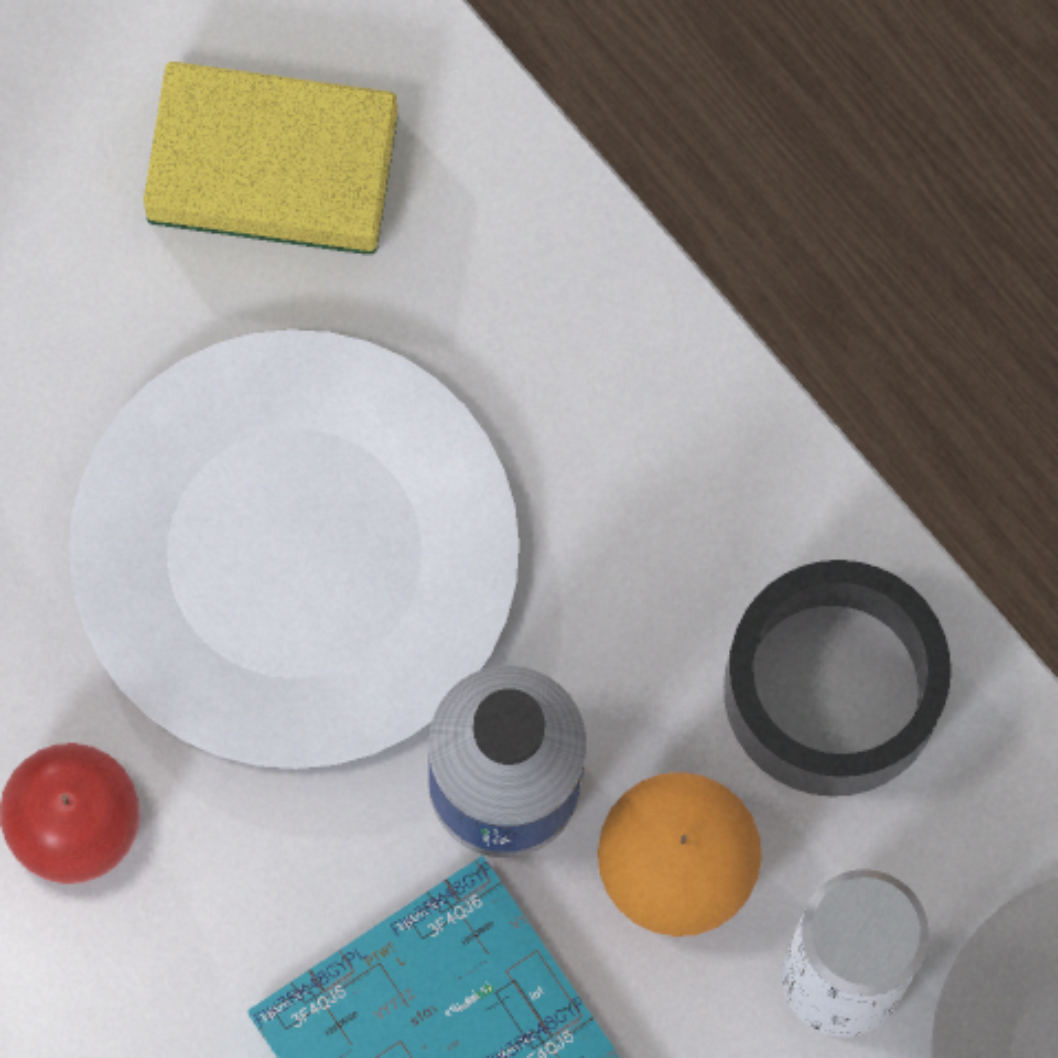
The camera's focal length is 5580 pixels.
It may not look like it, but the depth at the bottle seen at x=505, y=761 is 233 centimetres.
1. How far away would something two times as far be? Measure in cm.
That comes to 466 centimetres.
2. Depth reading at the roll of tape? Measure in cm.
The depth is 245 centimetres.
